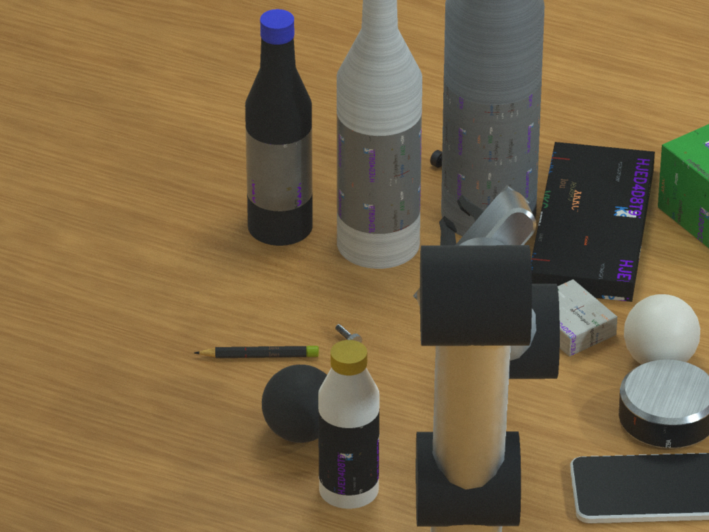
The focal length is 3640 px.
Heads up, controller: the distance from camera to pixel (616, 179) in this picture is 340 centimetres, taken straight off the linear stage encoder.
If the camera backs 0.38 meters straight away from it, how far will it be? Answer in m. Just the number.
3.78
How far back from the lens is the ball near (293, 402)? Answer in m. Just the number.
3.1
